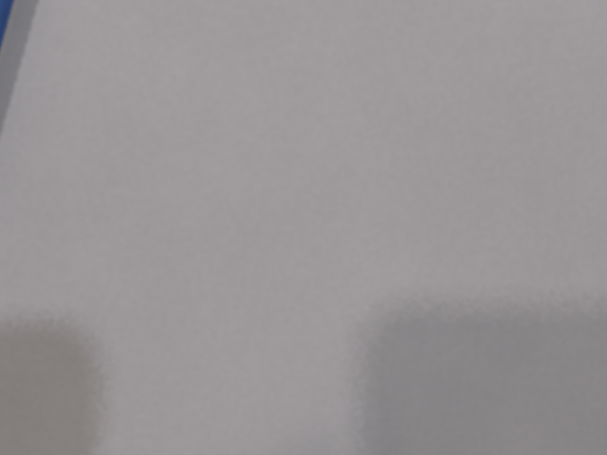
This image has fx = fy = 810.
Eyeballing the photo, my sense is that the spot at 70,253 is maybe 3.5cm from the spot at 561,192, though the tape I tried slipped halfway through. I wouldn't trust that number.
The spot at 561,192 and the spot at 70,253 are 5.7cm apart.
